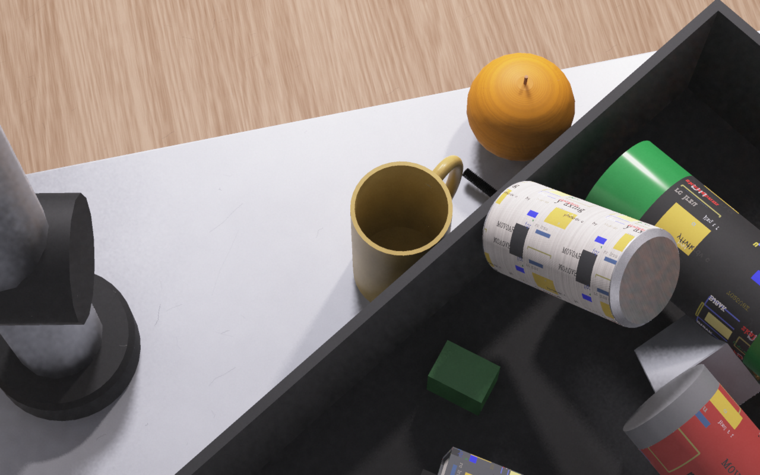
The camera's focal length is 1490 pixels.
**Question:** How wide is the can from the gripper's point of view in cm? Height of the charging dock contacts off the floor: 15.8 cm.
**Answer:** Around 6.4cm, I'd say.

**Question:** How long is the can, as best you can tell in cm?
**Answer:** Maybe 13.3cm.

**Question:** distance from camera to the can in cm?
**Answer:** 93.9cm, roughly.

